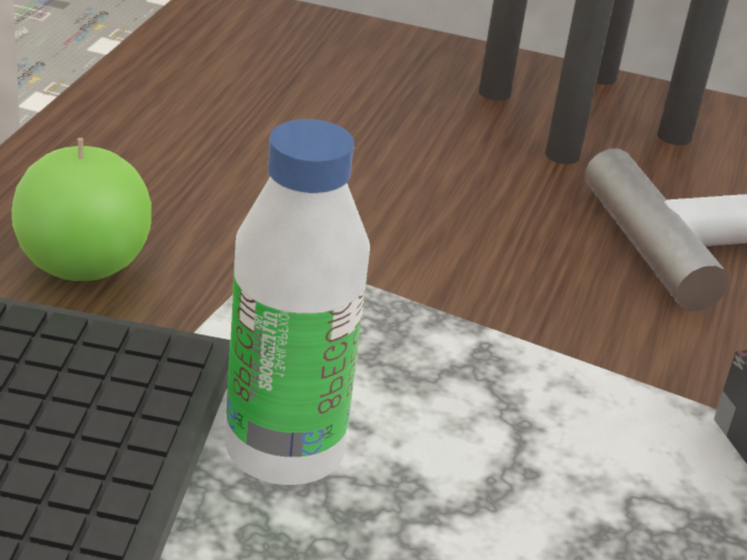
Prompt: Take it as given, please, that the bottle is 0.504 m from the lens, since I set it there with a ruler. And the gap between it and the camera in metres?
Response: 0.504 m from the camera.

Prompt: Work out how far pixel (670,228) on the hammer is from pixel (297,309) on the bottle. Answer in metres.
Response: I get 0.259 m.

